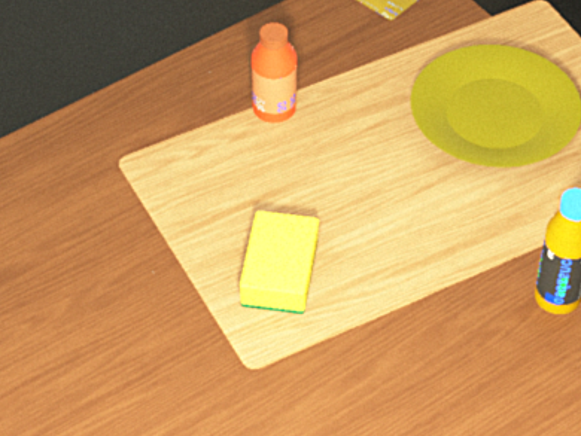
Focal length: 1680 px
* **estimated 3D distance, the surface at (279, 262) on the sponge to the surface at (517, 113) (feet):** 1.2
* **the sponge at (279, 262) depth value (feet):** 5.6
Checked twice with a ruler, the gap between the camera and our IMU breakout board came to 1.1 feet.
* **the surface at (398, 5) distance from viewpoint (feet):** 6.6
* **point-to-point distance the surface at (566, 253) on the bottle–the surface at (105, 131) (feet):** 1.8
